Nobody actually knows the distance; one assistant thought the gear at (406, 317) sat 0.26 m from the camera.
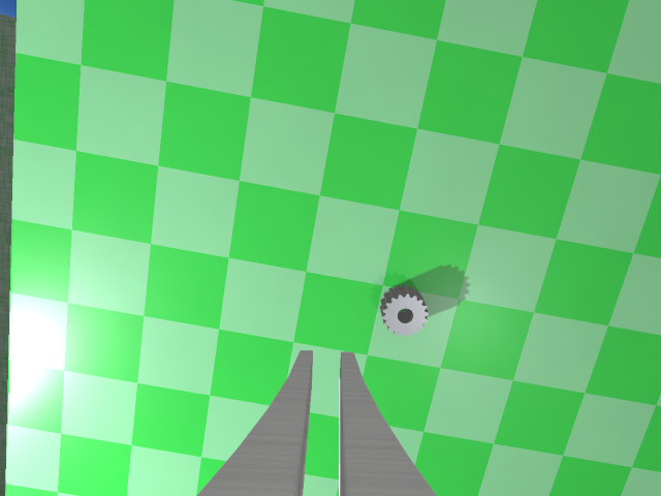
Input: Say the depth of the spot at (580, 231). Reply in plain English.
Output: The camera is 0.289 m from the spot at (580, 231).
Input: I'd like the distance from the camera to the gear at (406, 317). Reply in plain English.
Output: Its depth is about 0.294 m.
